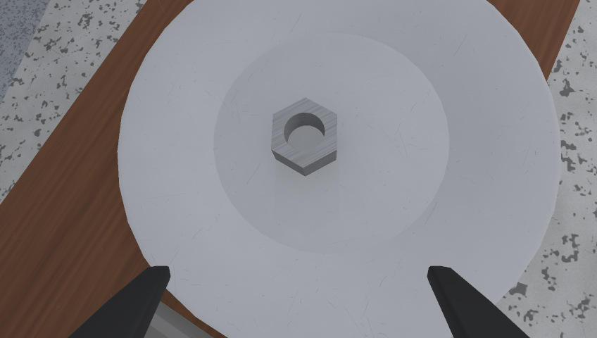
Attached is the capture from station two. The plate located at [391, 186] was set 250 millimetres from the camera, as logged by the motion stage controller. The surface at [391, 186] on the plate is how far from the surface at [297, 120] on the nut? I get 80 millimetres.
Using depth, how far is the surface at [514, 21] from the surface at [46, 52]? It comes to 382 millimetres.
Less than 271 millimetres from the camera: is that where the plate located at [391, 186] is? Yes.
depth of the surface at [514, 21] 281 millimetres from the camera.
